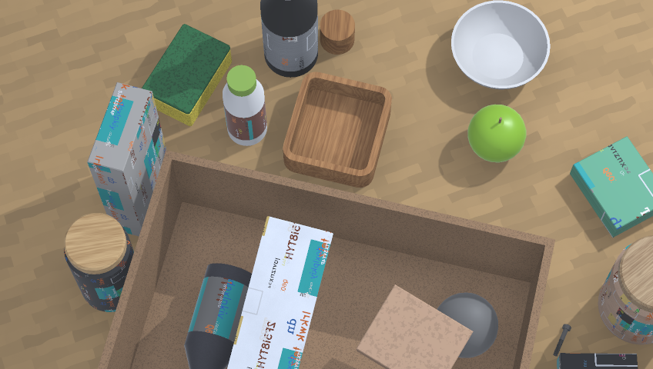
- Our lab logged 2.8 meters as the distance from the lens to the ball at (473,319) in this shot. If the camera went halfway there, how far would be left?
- 1.4 meters
